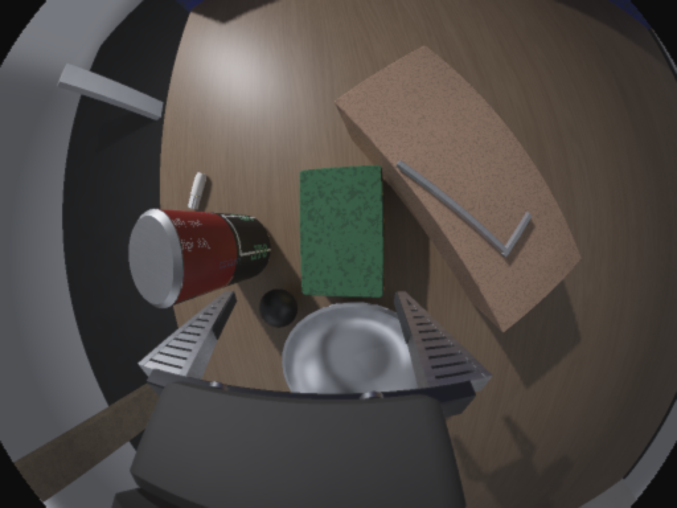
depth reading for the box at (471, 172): 122 millimetres.
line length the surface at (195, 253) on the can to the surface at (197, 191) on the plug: 148 millimetres.
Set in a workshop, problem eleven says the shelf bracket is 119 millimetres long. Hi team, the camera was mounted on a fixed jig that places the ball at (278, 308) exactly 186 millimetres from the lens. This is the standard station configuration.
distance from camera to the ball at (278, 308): 186 millimetres.
